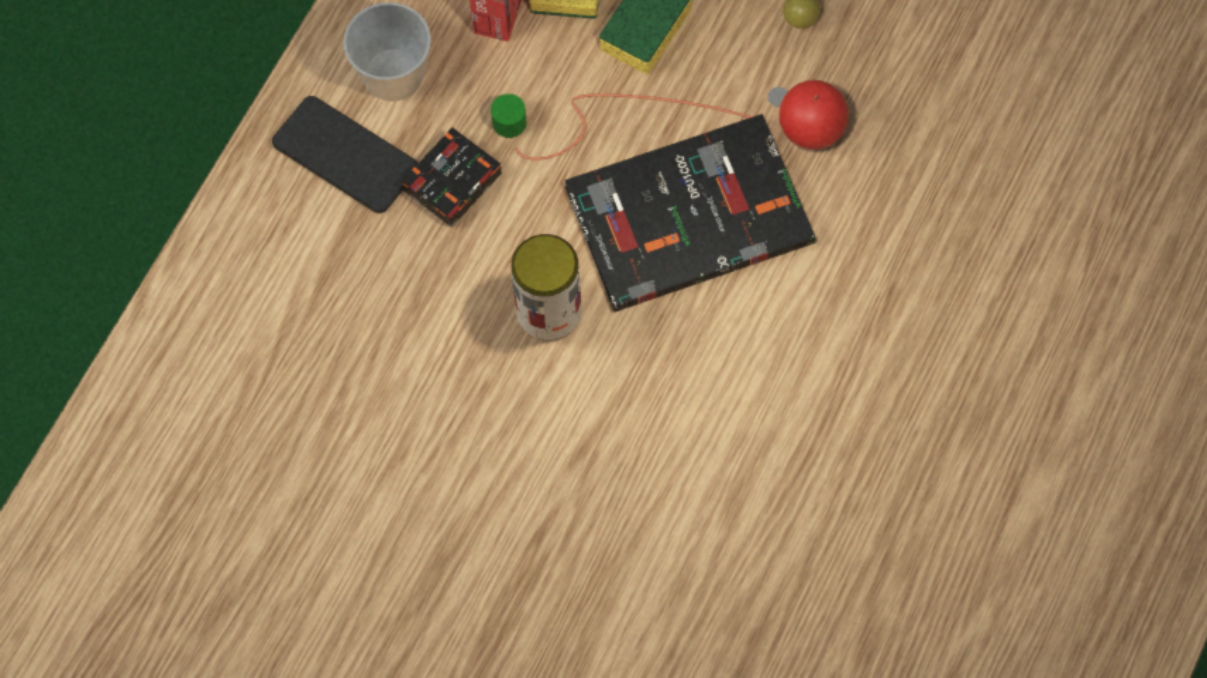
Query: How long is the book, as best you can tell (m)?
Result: 0.22 m
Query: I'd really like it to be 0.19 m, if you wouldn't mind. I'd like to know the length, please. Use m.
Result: 0.22 m
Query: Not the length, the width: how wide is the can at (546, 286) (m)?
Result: 0.06 m
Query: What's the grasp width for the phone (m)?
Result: 0.07 m
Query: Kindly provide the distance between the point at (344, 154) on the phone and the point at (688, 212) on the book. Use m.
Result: 0.36 m
